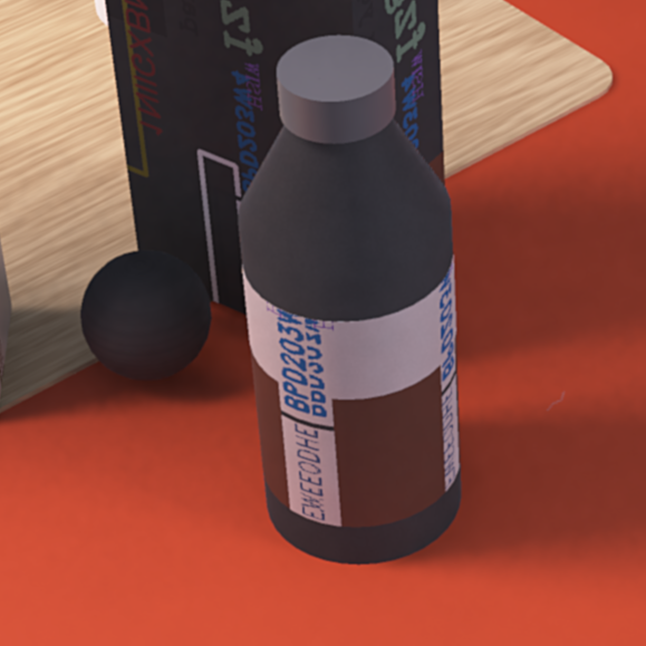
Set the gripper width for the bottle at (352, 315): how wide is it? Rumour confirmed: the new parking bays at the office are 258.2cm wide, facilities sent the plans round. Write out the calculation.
Depth ~ 70.6 cm
Opposite edges: (247, 304), (454, 295)
Span in pixels = sqrt((454 - 247)**2 + (304 - 295)**2) = 207 px
Focal length ~ 2620 px
Physical span = depth * span in pixels / focal length = 70.6 * 207 / 2620 = 5.6 cm
